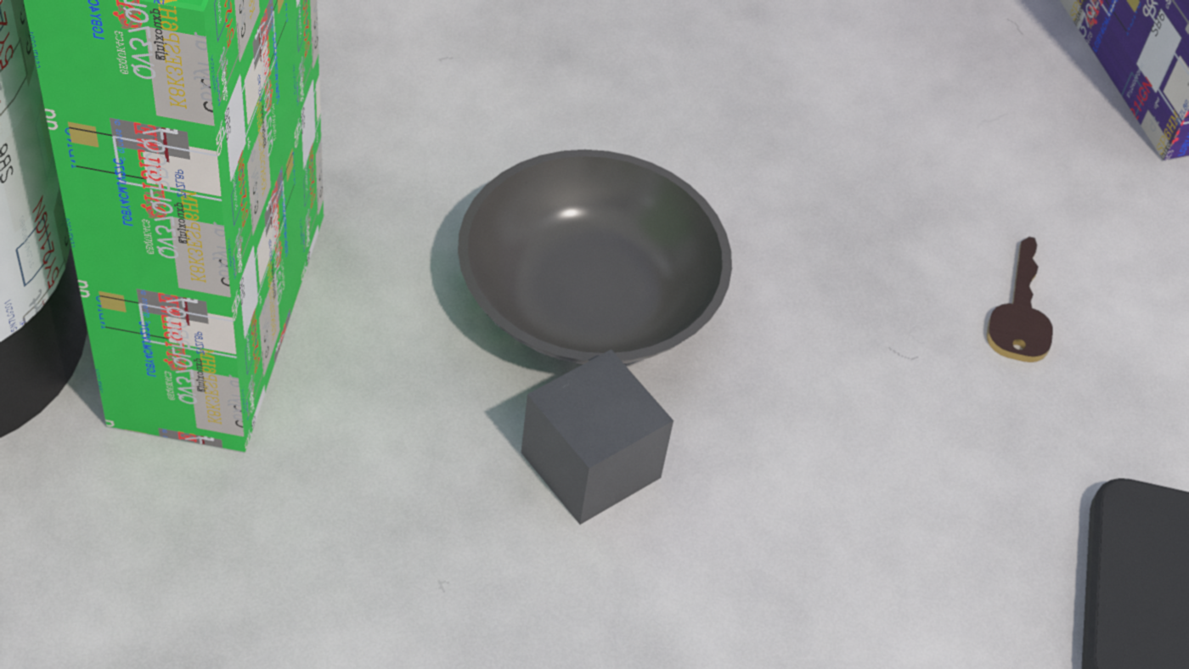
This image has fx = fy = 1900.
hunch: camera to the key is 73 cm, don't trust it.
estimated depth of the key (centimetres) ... 59.5
